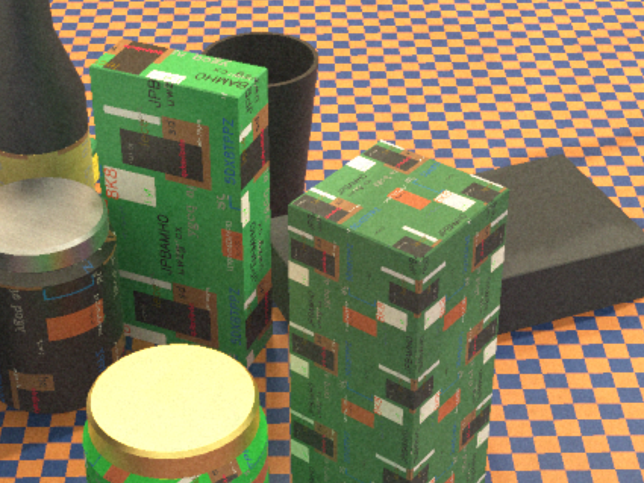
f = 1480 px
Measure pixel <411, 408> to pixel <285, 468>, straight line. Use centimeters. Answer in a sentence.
It's about 16.3 cm.
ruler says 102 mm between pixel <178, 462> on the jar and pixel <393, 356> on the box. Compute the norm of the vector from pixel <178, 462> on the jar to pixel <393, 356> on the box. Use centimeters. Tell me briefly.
10.2 cm
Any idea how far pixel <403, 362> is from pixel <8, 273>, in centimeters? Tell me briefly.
Straight line: 24.1 cm.
